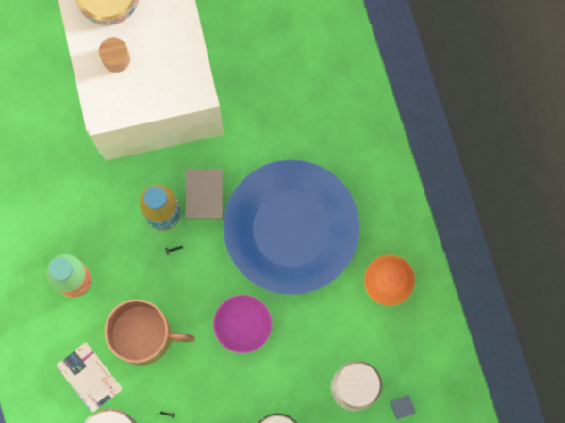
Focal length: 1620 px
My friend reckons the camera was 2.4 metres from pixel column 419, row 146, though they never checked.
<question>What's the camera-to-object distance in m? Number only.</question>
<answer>3.07</answer>
